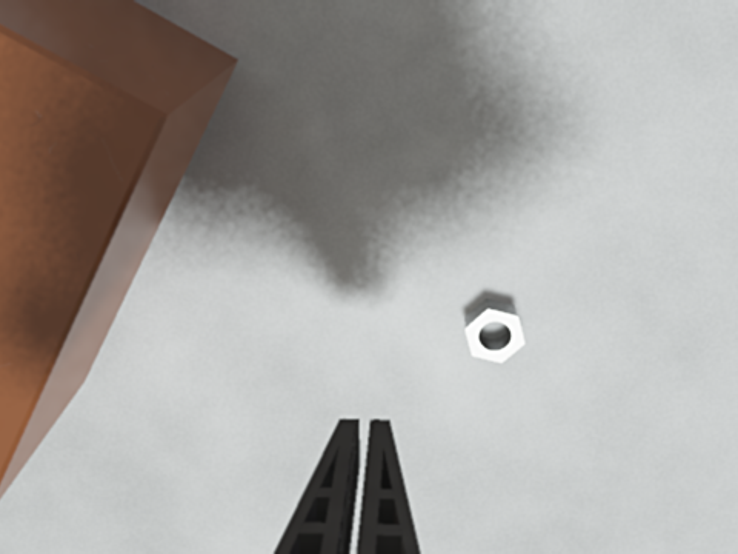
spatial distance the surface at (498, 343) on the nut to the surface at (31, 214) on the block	4 in
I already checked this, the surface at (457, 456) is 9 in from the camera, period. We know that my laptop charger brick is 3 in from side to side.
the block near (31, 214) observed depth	6 in
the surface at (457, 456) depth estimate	9 in
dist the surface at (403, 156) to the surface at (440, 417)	3 in
